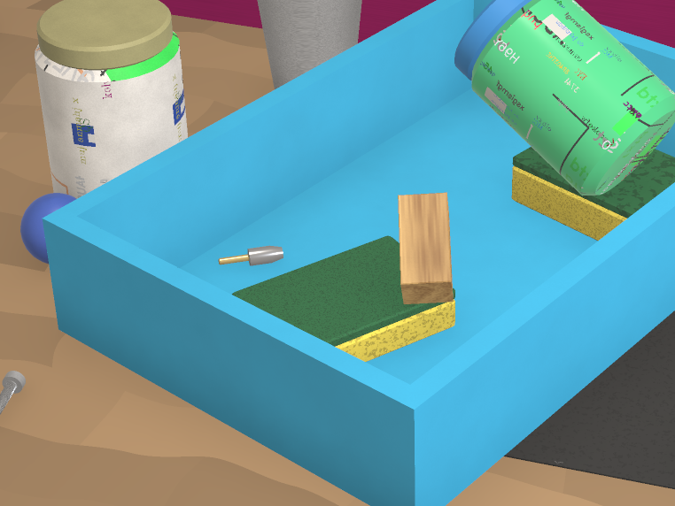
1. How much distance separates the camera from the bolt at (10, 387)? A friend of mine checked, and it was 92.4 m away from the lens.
That 92.4 m doesn't fit this picture. I'd estimate 92.4 cm.
